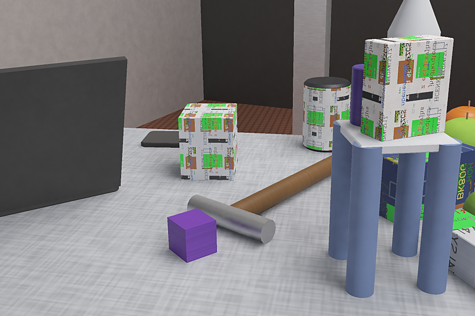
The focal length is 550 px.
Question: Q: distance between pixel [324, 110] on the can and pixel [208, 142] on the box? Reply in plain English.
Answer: Looks like 20.8 cm.

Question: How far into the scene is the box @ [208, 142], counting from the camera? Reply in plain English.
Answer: Close to 75.3 cm.

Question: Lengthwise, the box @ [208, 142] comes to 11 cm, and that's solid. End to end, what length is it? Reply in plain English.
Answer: 11 cm end to end.

